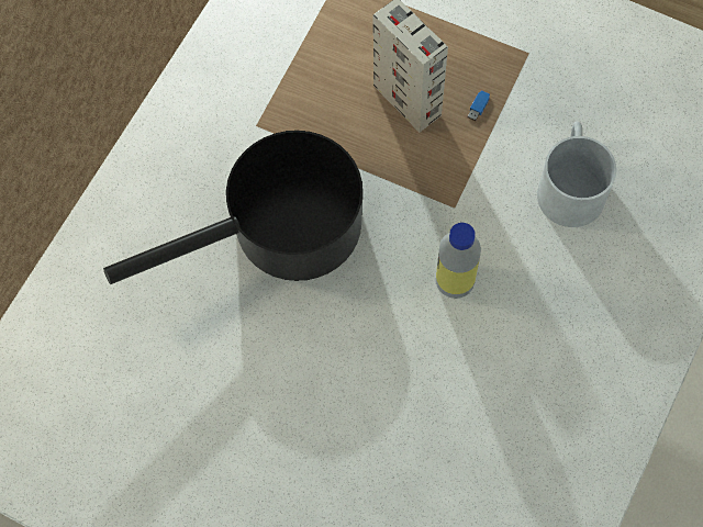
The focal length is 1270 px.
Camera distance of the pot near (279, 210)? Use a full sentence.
Along the camera's viewing axis, the pot near (279, 210) is 1.66 metres out.
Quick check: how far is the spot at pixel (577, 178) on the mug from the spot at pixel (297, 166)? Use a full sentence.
The Euclidean distance from the spot at pixel (577, 178) on the mug to the spot at pixel (297, 166) measures 0.37 metres.
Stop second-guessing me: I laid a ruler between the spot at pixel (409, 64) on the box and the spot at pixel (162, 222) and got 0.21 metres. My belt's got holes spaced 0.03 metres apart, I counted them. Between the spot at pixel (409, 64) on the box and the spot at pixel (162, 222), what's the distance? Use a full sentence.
The direct distance between the spot at pixel (409, 64) on the box and the spot at pixel (162, 222) works out to 0.21 metres.
